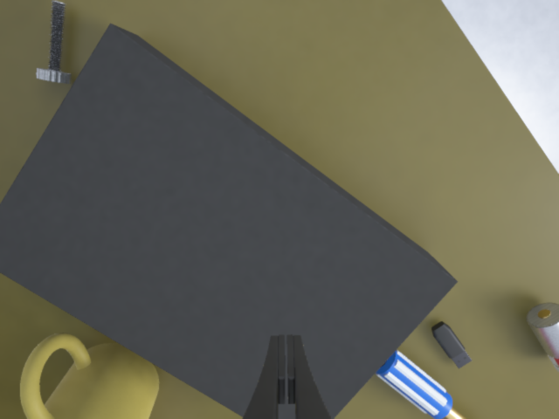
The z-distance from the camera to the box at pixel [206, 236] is 25.6 cm.
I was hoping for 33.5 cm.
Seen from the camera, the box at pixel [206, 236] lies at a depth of 25.6 cm.
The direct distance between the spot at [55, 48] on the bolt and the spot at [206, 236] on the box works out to 14.7 cm.
